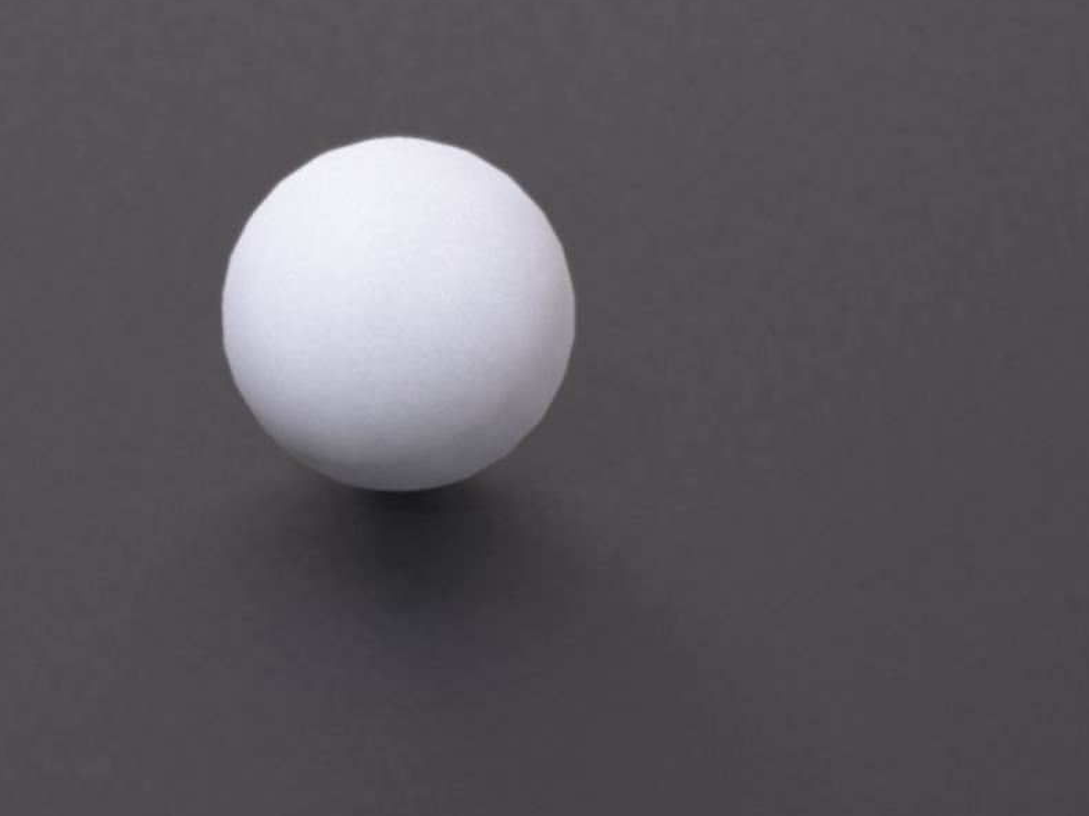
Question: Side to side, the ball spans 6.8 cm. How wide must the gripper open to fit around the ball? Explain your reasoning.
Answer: True span = 6.8 cm, as given
There's nothing to calculate: the width is 6.8 cm.
